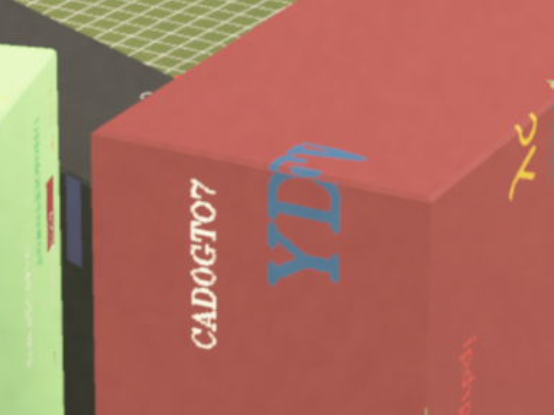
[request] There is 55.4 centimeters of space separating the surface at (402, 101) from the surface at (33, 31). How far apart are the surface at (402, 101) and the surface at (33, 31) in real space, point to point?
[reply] 55.4 centimeters
